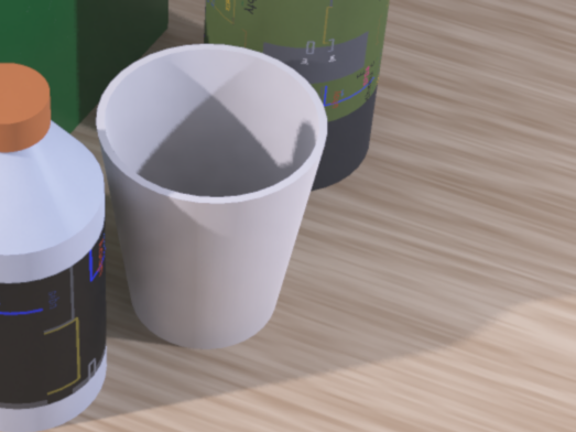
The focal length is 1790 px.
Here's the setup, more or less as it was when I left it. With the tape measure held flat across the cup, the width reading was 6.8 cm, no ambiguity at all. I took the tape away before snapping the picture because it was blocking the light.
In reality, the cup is 6.8 cm wide.
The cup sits 62.5 cm from the camera.
